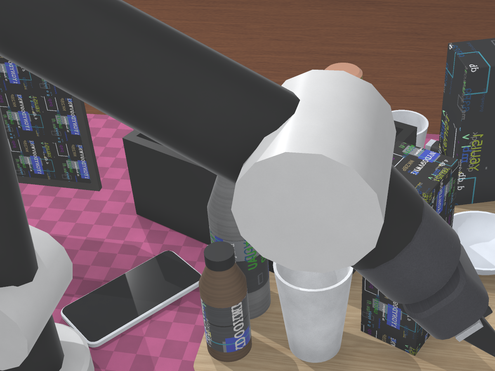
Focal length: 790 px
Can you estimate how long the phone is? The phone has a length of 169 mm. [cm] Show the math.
Real span = 16.9 cm (given)
No estimate is needed, so the answer is 16.9 cm.
